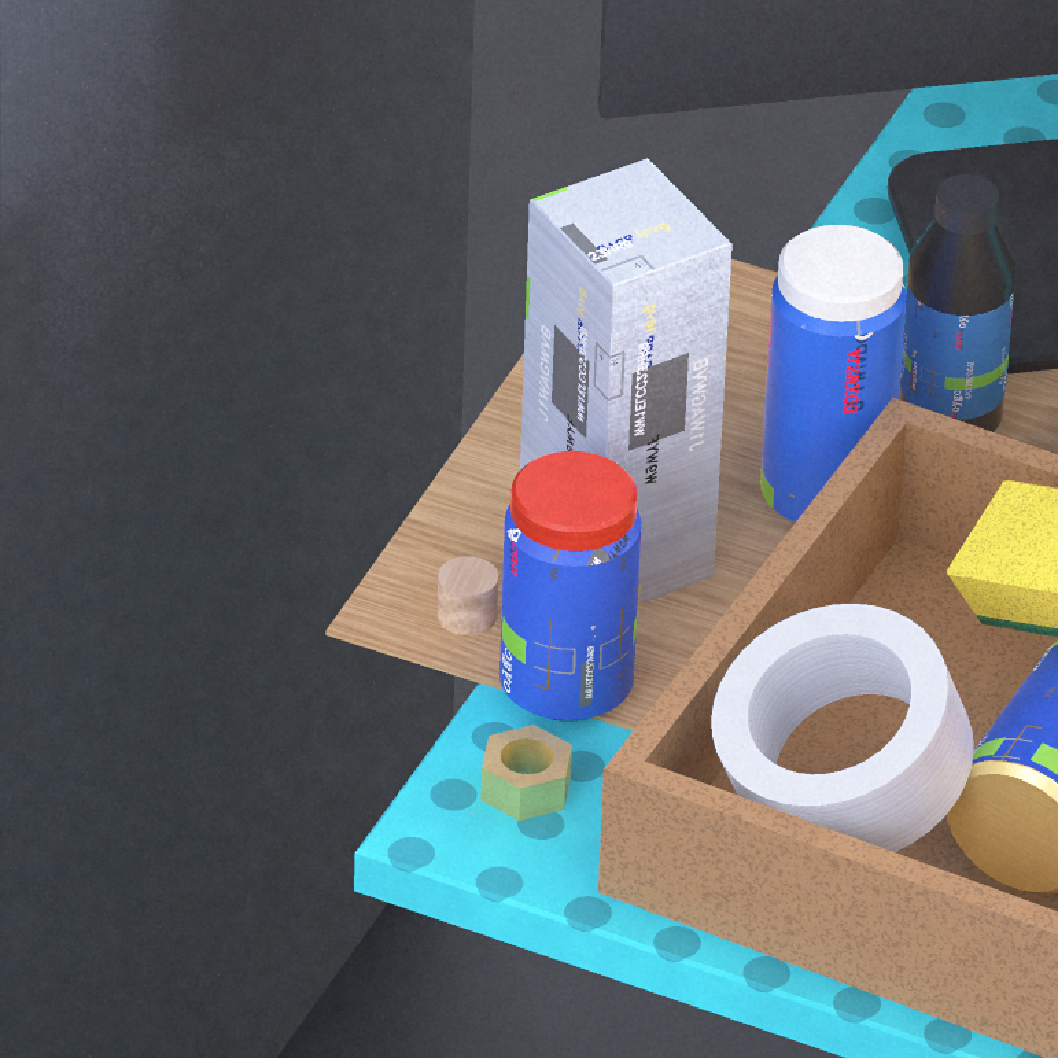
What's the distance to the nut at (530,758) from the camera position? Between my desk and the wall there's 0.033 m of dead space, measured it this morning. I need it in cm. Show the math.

Actual size: about 4.0 cm
Edges: (482, 769), (569, 775)
Size in the image = sqrt((569 - 482)^2 + (775 - 769)^2) = 87 px
Focal length: about 8590 px
Depth = focal length * actual size / size in the image = 8590 * 4.0 / 87 = 394.9 cm
